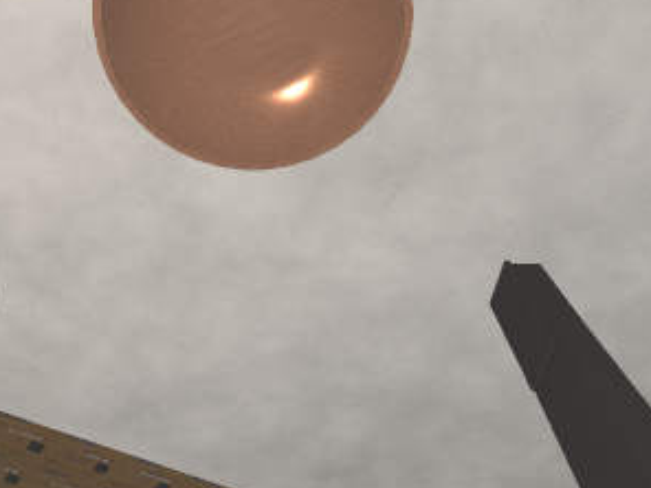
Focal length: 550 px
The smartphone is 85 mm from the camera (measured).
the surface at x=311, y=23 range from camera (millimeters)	222
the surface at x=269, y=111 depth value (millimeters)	238
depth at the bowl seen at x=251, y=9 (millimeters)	216
